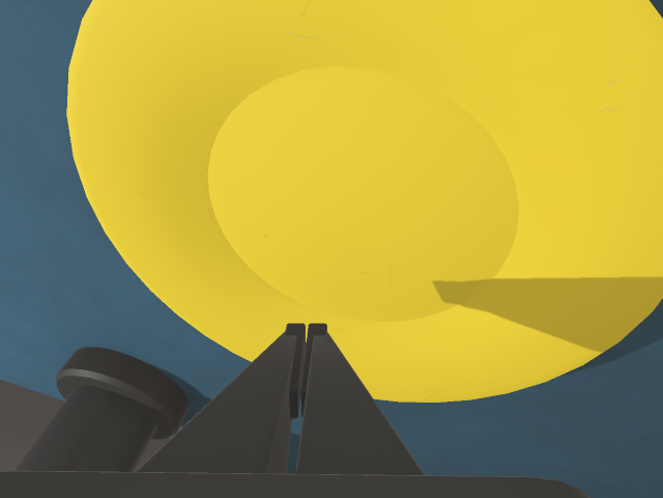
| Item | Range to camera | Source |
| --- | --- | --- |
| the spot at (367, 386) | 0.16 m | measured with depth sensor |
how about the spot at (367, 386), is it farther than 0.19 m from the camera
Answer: No
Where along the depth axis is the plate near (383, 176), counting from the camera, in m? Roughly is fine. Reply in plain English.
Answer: 0.11 m.
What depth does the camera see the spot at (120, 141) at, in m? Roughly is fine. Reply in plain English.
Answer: It's 0.11 m away.
